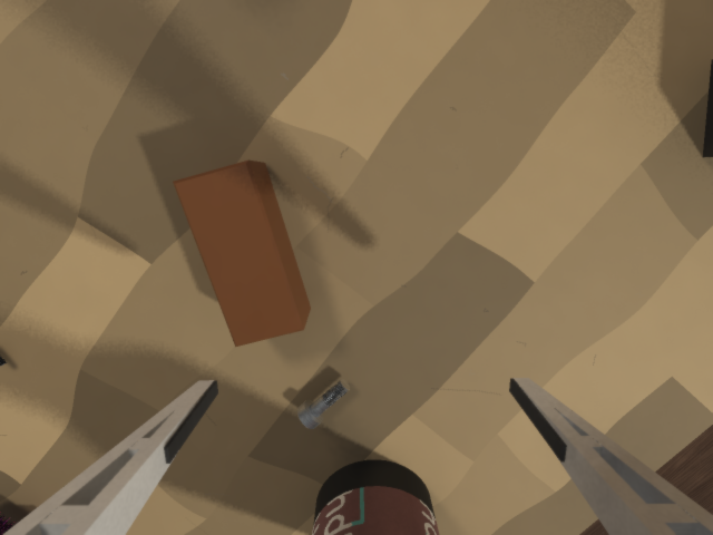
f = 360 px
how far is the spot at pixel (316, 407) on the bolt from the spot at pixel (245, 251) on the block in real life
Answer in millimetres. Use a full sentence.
The 3D distance between the spot at pixel (245, 251) on the block and the spot at pixel (316, 407) on the bolt comes to 75 mm.
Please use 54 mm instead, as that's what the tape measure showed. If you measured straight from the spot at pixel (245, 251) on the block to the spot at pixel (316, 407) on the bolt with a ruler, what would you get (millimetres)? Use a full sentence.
Between the spot at pixel (245, 251) on the block and the spot at pixel (316, 407) on the bolt, the distance is 54 mm.
